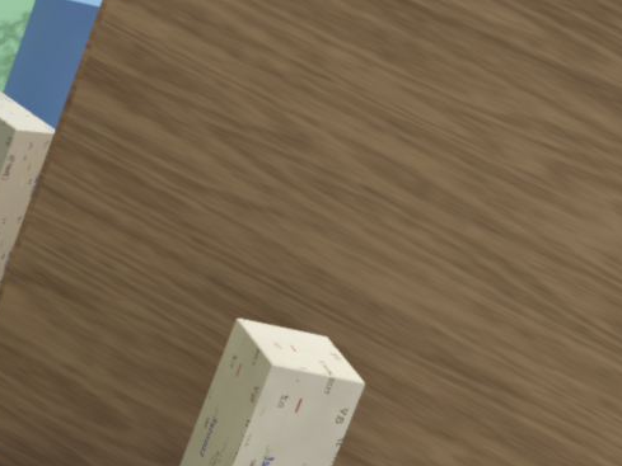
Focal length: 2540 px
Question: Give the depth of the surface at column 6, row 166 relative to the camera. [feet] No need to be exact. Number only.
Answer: 6

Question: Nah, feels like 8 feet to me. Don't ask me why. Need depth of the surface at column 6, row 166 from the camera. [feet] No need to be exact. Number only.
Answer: 6

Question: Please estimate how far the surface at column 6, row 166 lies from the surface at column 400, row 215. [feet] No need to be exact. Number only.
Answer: 1

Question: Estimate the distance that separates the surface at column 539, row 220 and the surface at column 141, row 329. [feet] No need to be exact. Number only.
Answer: 1

